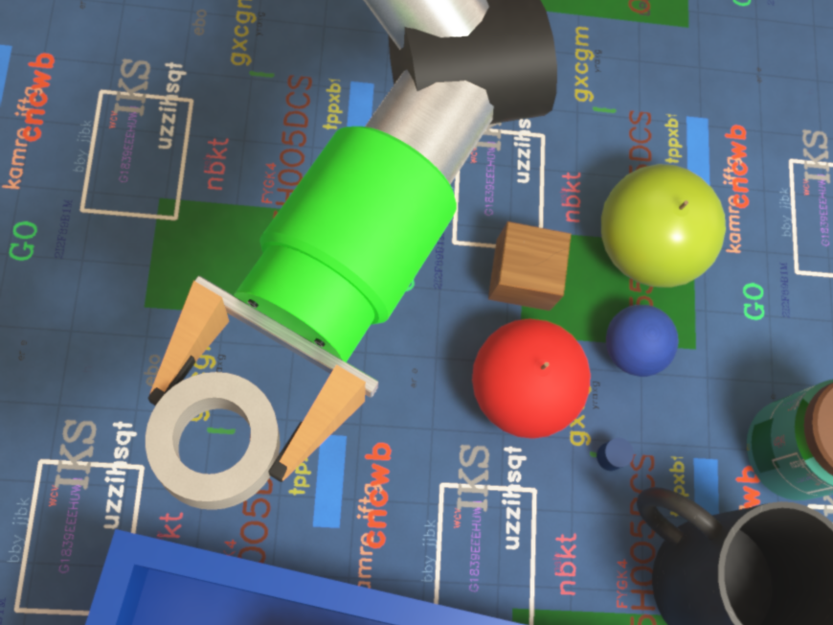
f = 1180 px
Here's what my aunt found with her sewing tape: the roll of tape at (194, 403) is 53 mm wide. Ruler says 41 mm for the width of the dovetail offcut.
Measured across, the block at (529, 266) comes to 42 mm.
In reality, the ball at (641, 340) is 41 mm wide.
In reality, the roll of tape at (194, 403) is 53 mm wide.
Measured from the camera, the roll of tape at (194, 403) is 496 mm away.
